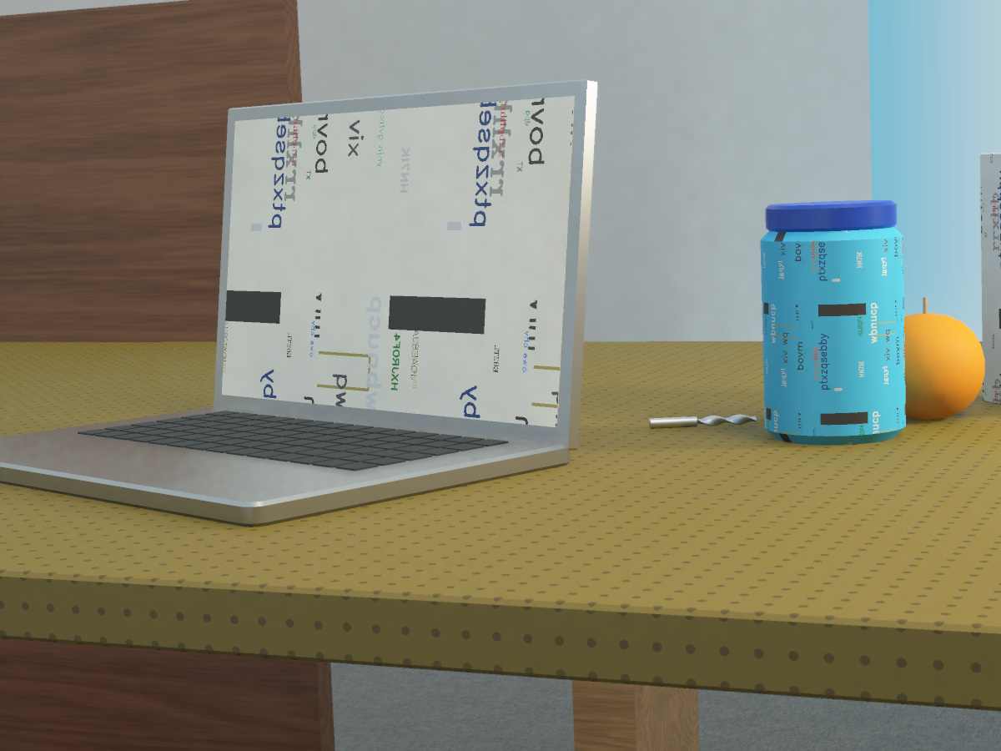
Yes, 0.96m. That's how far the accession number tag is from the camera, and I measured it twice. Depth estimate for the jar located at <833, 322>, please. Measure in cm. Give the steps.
True size ~ 7.9 cm
Opposite edges: (762, 323), (903, 321)
Apparent size = sqrt((903 - 762)**2 + (323 - 321)**2) = 141 px
Focal length ~ 1900 px
Depth = focal length * true size / apparent size = 1900 * 7.9 / 141 = 106.5 cm
